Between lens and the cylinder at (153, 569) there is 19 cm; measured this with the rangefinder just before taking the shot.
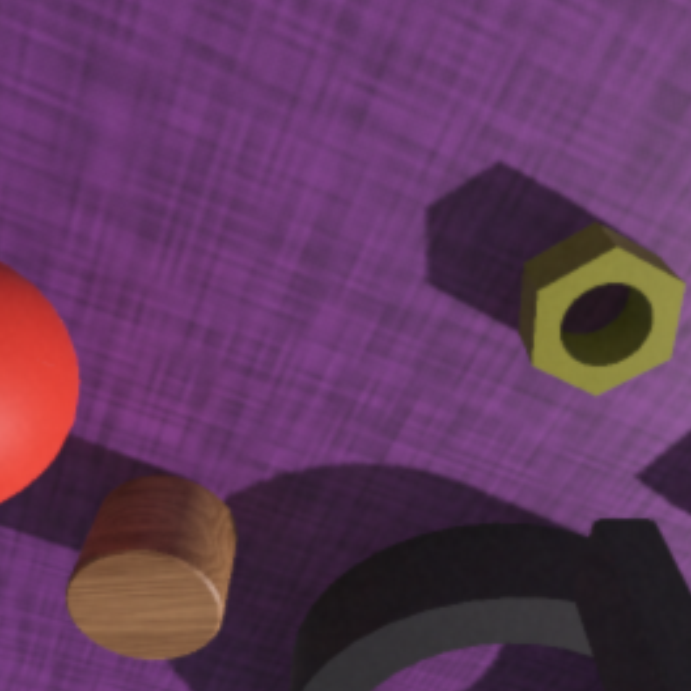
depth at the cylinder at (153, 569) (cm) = 19
